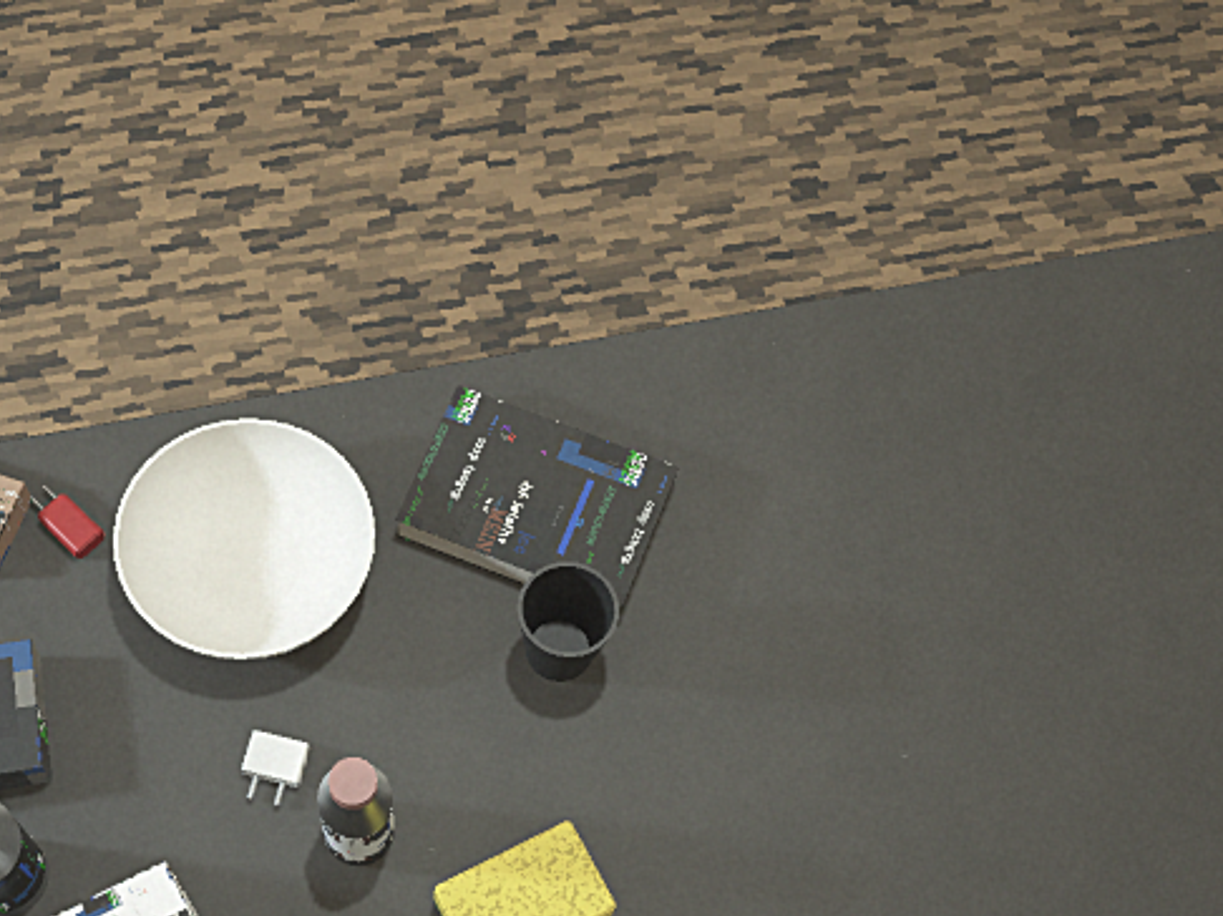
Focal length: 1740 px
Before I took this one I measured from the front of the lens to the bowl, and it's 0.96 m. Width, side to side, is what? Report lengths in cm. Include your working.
Distance from the camera ≈ 96.0 cm (from the question)
Opposite edges: (114, 539), (373, 539)
Span in pixels = 373 - 114 = 259 px
True span = distance from the camera * span in pixels / focal length = 96.0 * 259 / 1740 = 14.3 cm
